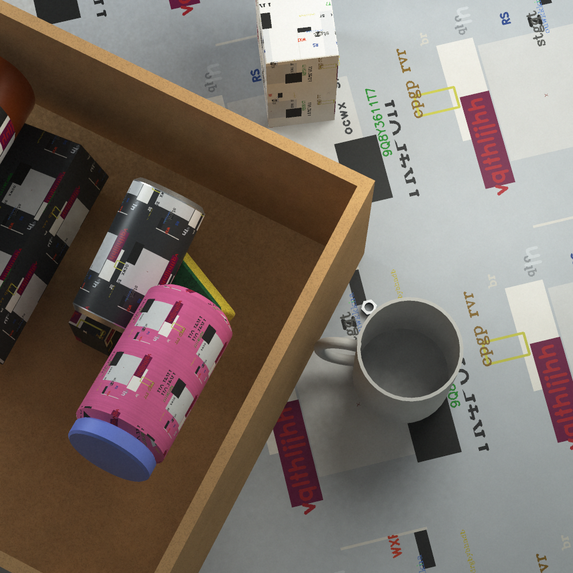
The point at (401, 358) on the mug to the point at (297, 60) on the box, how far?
The distance is about 0.29 m.
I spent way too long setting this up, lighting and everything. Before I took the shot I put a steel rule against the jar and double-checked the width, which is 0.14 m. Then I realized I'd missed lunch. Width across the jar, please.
Using the given value, 0.14 m.
